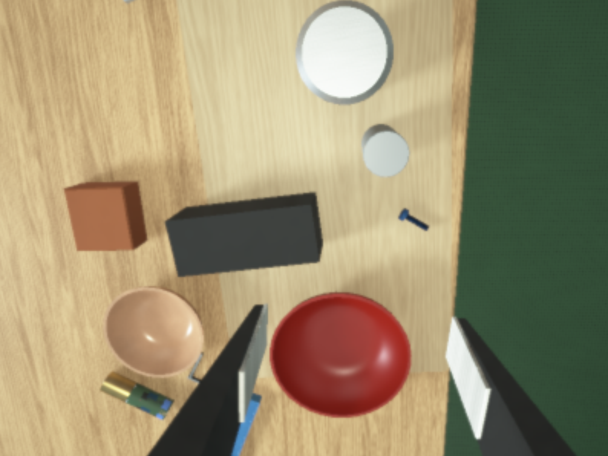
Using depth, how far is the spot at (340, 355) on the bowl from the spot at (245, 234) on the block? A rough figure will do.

~6 in

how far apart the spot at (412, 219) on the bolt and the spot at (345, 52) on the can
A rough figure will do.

I'd say 7 in.

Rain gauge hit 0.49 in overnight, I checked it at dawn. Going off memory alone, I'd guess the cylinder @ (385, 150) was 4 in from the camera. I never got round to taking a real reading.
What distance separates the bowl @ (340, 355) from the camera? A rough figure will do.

Looks like 17 in.

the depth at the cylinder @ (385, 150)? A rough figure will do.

The camera is 12 in from the cylinder @ (385, 150).

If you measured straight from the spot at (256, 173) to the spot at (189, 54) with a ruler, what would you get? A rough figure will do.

Looks like 4 in.

